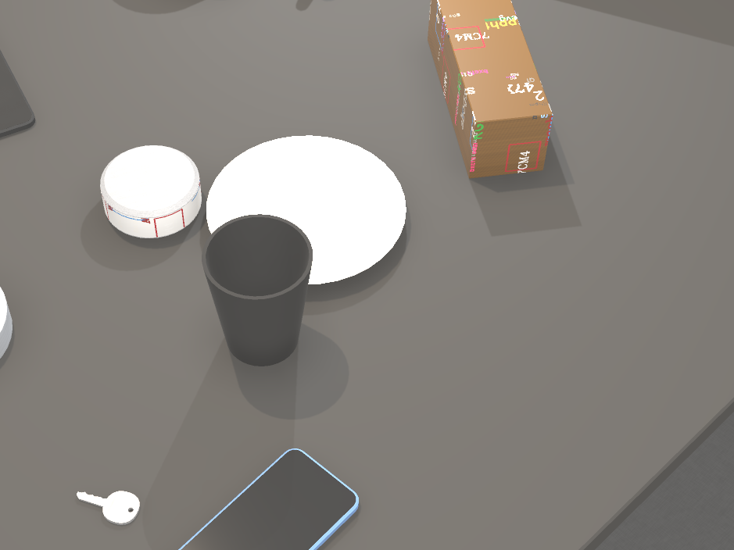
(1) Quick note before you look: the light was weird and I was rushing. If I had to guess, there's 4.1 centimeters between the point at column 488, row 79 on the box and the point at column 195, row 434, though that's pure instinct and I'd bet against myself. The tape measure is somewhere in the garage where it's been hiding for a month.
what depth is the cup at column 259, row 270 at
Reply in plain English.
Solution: Depth: 108.5 centimeters.
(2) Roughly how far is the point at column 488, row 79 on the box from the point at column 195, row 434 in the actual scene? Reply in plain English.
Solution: Around 41.2 centimeters, point to point.
